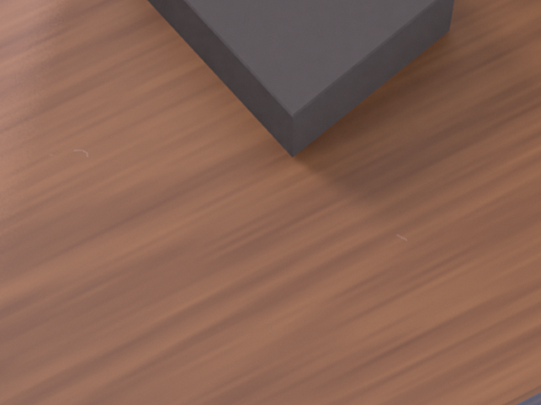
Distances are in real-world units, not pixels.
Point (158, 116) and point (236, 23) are 0.06m apart.
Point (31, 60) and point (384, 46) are 0.148m apart.
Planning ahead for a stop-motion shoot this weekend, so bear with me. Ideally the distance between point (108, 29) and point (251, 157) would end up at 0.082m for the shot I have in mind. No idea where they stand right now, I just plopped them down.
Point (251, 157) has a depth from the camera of 0.971m.
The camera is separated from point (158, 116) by 0.977m.
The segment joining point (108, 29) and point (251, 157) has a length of 0.081m.
